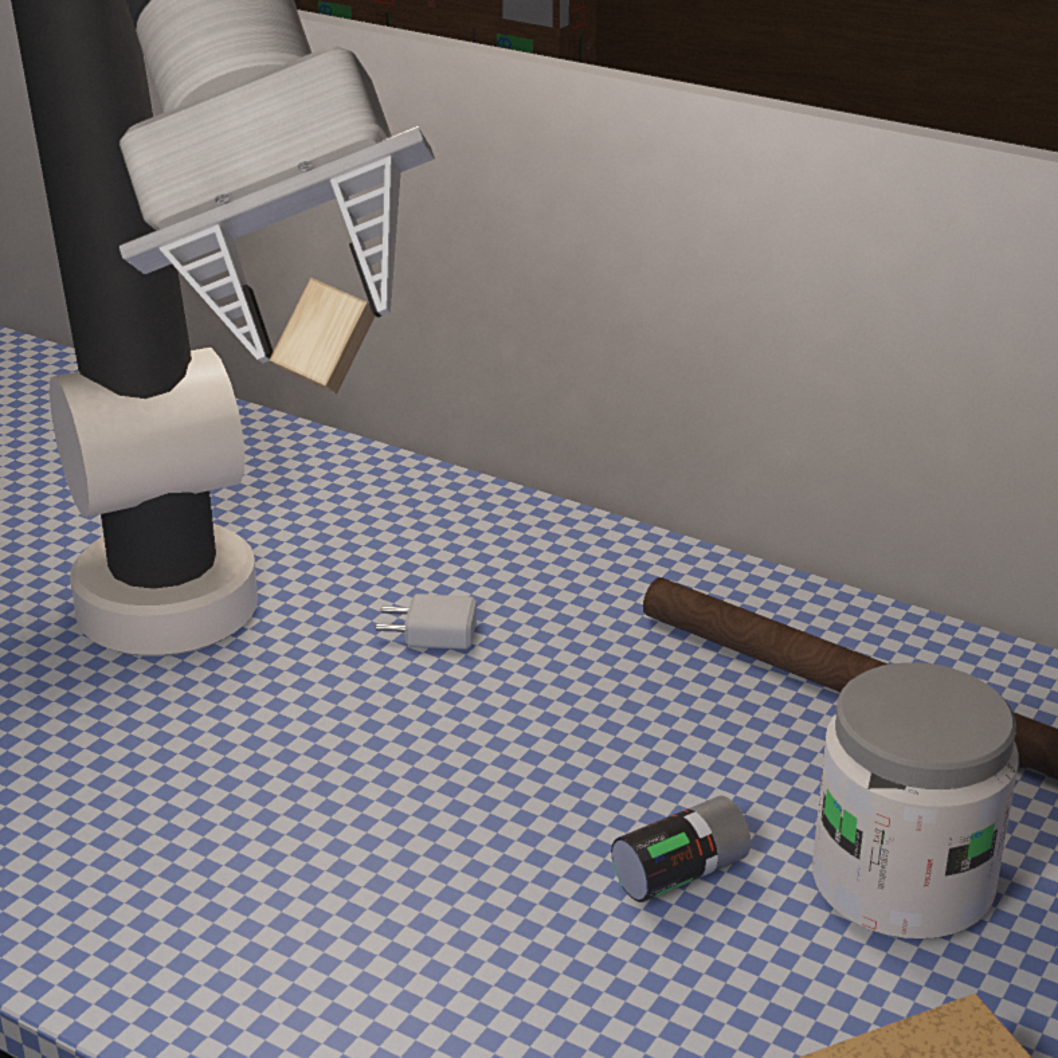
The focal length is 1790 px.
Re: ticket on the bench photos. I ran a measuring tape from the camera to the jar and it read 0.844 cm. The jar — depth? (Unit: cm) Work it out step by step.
0.844 cm can't be right, so I'll go by the picture.
True size ≈ 12.8 cm
Edge pixels: (898, 936), (932, 665)
Size in the image = √((932 − 898)² + (936 − 665)²) = 273 px
Depth = focal length × true size ÷ size in the image = 1790 × 12.8 ÷ 273 = 83.9 cm
